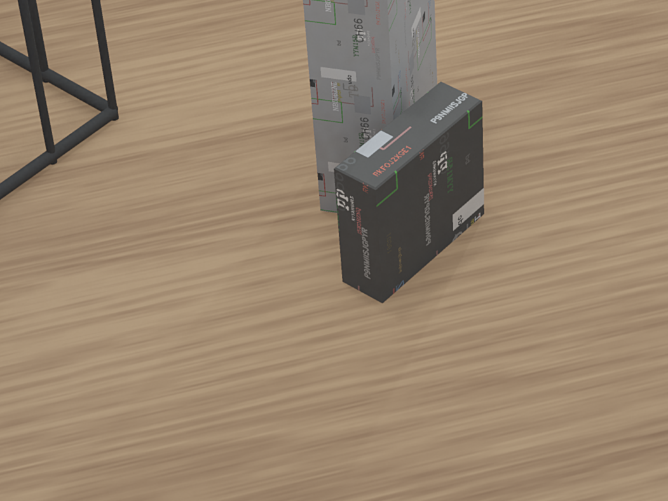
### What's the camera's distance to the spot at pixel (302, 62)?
Approx. 1263 mm

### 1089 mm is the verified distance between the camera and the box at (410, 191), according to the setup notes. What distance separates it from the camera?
1089 mm

